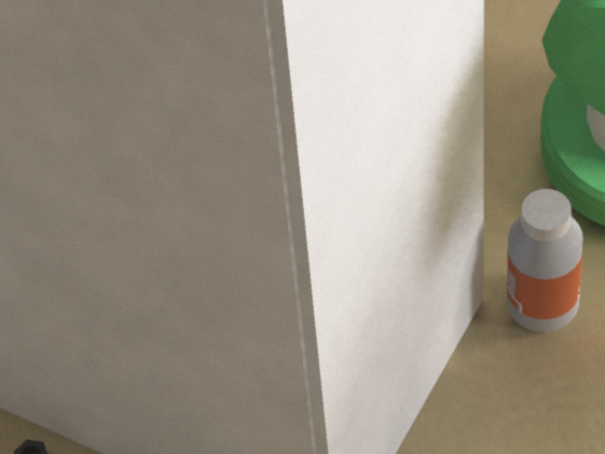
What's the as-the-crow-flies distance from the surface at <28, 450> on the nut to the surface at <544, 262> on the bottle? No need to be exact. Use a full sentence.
From the surface at <28, 450> on the nut to the surface at <544, 262> on the bottle it is 0.3 m.

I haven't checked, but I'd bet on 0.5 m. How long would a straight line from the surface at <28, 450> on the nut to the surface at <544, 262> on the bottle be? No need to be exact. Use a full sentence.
The Euclidean distance from the surface at <28, 450> on the nut to the surface at <544, 262> on the bottle measures 0.3 m.

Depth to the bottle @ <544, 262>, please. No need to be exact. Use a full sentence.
The camera is separated from the bottle @ <544, 262> by 1.6 m.

